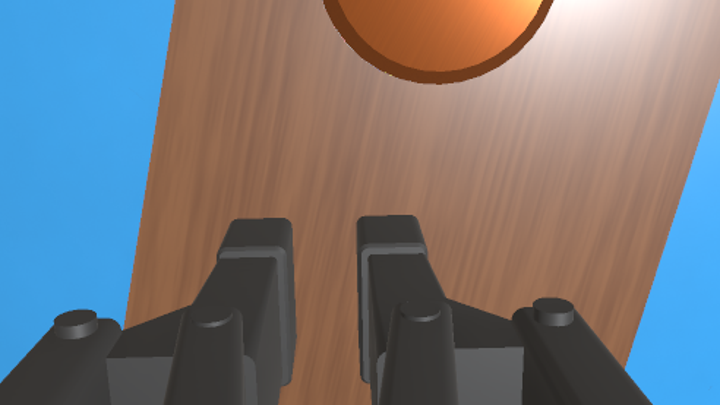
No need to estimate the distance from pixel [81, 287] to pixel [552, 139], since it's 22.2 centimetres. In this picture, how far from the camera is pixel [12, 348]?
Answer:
The depth is 35.7 centimetres.
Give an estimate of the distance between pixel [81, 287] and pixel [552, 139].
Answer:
The stated value is 22.2 centimetres.
